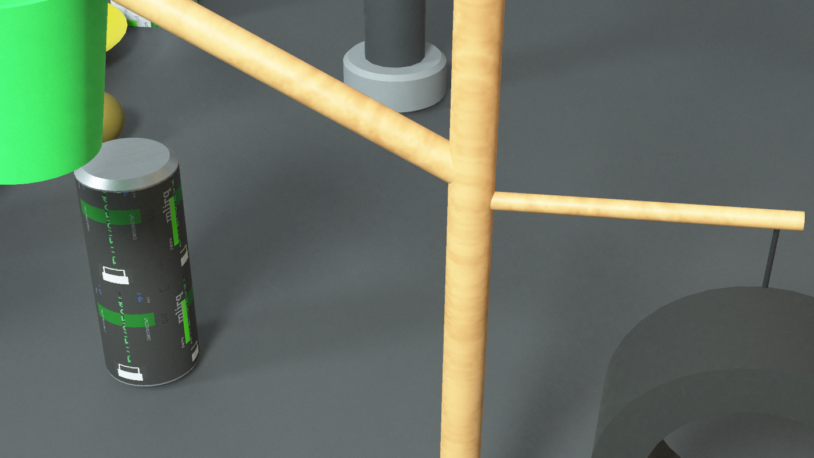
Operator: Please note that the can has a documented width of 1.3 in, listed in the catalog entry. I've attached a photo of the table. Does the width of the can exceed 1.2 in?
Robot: Yes.
